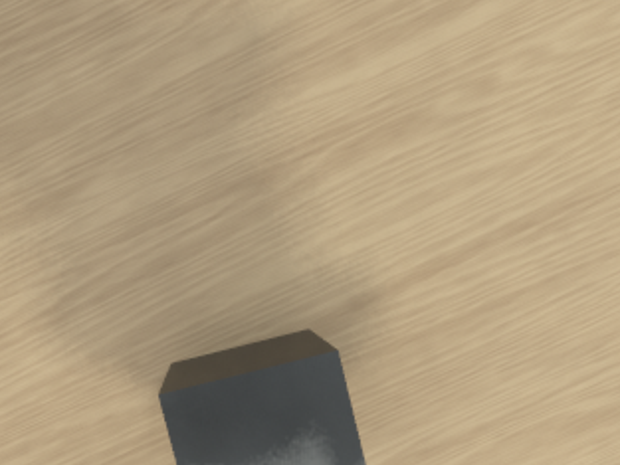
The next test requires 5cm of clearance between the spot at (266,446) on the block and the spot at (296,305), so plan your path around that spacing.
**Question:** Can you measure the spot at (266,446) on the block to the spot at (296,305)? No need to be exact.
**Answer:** 7cm

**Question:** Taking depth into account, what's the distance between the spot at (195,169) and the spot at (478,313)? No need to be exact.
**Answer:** 13cm

